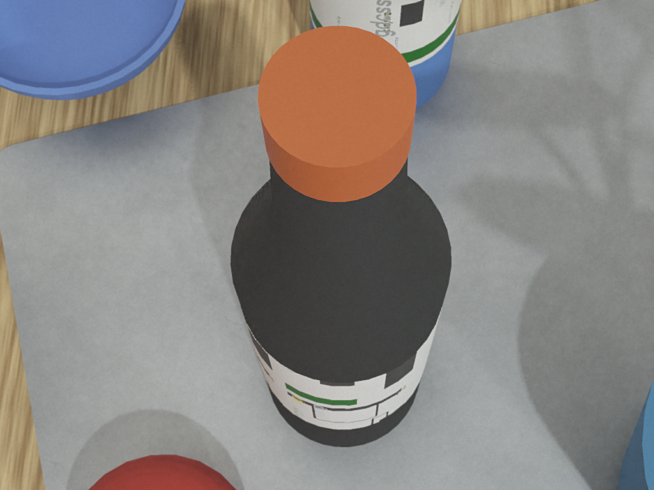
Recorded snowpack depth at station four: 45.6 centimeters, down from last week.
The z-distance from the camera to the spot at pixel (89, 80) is 45.9 centimeters.
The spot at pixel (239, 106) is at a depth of 45.8 centimeters.
